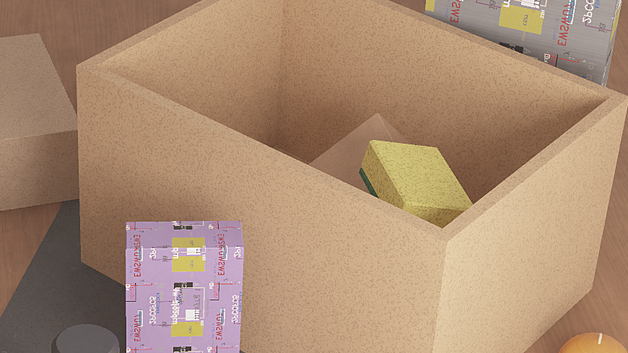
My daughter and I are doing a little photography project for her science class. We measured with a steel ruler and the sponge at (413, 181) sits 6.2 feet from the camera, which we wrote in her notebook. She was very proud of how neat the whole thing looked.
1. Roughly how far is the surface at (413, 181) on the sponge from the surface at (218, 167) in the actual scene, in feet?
0.7 feet
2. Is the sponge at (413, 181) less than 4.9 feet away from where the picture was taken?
No
